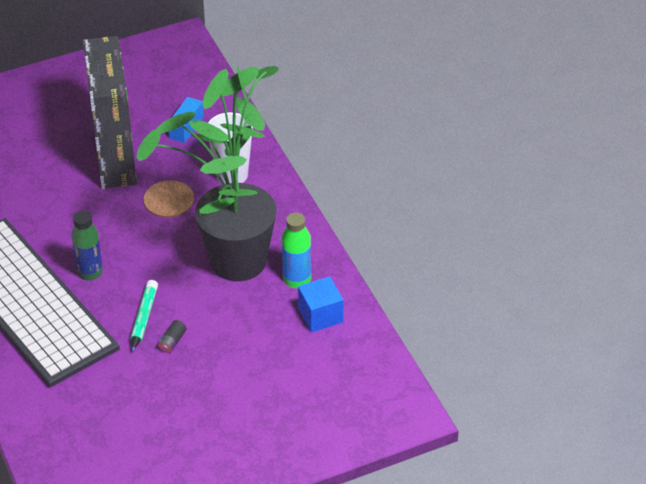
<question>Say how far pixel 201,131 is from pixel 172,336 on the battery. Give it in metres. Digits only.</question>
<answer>0.35</answer>
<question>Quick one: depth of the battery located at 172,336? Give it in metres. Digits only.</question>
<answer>2.91</answer>
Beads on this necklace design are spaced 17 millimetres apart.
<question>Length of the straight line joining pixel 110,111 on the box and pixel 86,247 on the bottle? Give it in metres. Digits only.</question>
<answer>0.24</answer>
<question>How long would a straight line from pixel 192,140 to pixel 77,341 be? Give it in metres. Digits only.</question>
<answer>0.51</answer>
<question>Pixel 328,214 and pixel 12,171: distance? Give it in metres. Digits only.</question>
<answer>0.99</answer>
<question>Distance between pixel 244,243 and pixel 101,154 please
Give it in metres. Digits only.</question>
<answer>0.35</answer>
